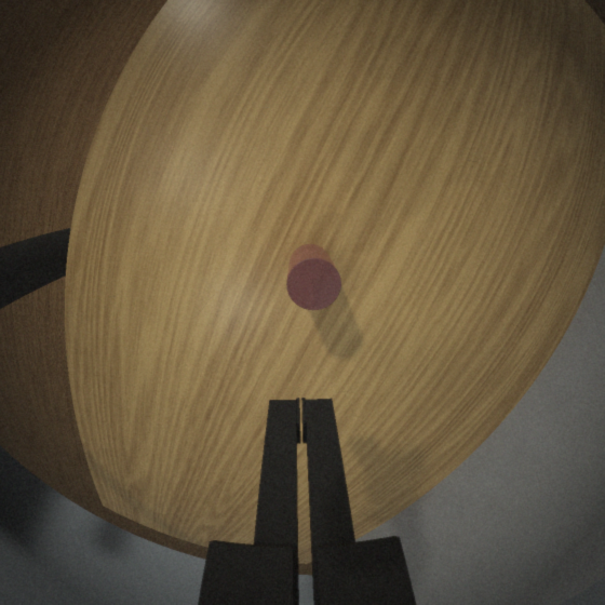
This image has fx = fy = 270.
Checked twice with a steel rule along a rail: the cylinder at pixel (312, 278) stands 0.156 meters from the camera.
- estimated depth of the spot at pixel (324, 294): 0.16 meters
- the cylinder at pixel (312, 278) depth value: 0.156 meters
